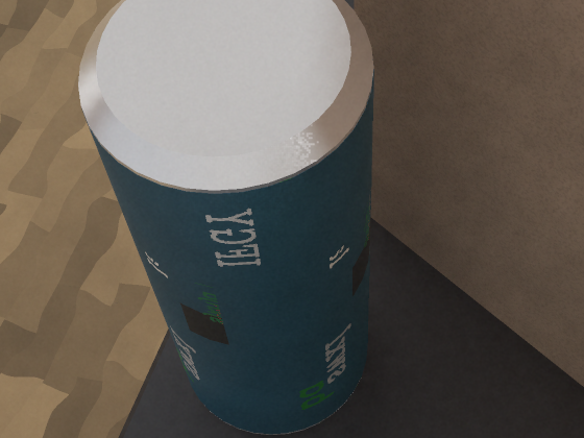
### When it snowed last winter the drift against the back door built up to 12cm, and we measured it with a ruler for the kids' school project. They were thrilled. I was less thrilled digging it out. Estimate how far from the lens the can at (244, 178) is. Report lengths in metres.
0.163

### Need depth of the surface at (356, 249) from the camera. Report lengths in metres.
0.208

